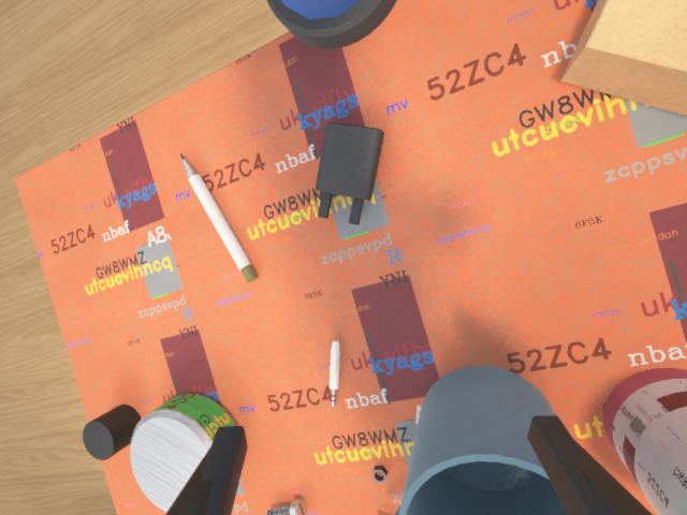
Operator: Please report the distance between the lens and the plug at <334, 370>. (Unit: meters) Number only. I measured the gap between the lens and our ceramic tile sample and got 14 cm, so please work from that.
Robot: 0.258
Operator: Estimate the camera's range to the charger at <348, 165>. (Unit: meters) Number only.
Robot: 0.233
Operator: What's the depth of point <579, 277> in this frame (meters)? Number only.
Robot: 0.213
